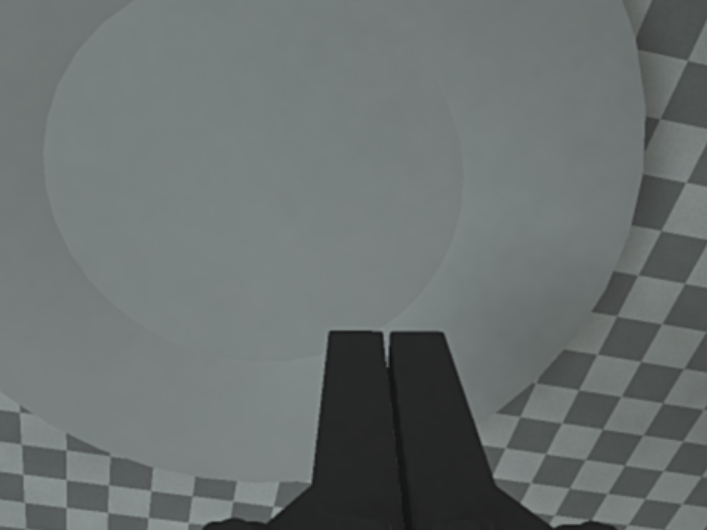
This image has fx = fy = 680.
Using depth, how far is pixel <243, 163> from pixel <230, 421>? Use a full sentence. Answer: Between pixel <243, 163> and pixel <230, 421>, the distance is 7.8 cm.
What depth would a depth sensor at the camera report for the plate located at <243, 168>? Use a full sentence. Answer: The distance between the lens and the plate located at <243, 168> is 16.6 cm.
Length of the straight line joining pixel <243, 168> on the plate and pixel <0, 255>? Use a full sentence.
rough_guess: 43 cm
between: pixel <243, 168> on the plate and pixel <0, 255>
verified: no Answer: The 3D distance between pixel <243, 168> on the plate and pixel <0, 255> comes to 6.5 cm.
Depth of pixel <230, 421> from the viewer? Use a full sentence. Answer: Measured from the camera, pixel <230, 421> is 19.9 cm away.
